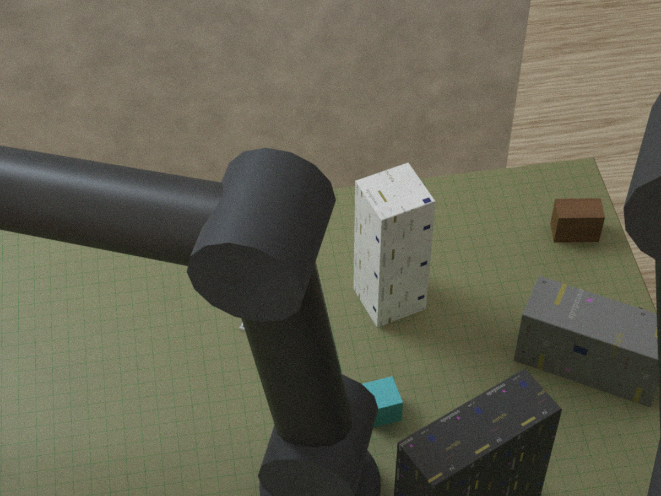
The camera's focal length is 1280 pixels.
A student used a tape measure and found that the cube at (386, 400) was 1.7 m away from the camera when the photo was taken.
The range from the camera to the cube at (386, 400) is 1.7 m.
